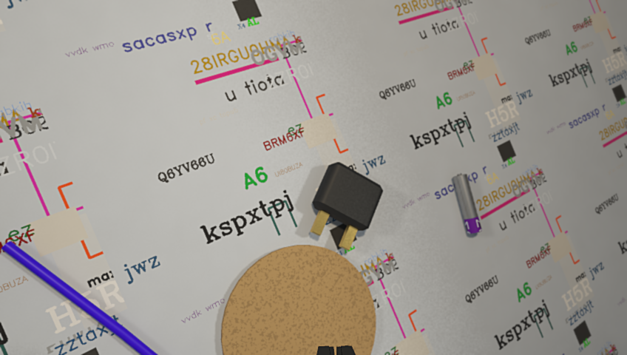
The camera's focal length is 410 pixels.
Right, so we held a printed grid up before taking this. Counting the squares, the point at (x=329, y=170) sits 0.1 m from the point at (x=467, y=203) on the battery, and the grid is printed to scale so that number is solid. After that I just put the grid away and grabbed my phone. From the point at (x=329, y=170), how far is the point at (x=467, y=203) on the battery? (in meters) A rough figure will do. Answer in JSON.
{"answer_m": 0.1}
